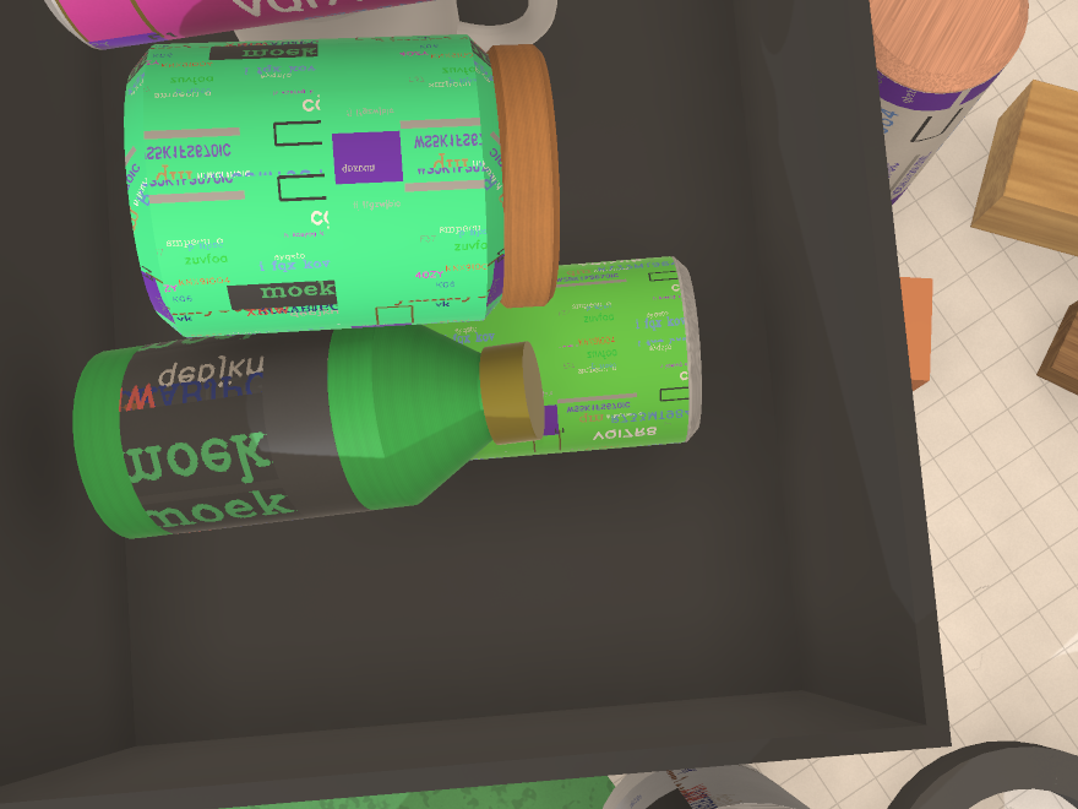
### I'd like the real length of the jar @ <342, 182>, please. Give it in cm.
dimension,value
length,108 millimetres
10.8 centimetres

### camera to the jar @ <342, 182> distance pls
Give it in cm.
33.4 centimetres

